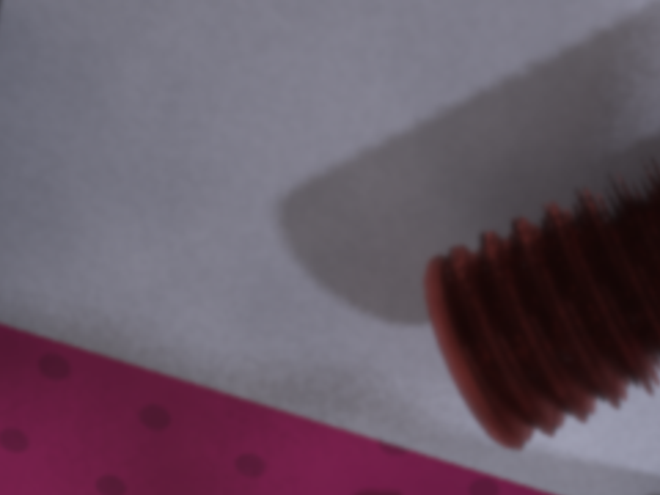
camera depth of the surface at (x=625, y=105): 6.6 cm
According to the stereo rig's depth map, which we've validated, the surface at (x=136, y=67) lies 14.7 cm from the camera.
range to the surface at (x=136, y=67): 14.7 cm
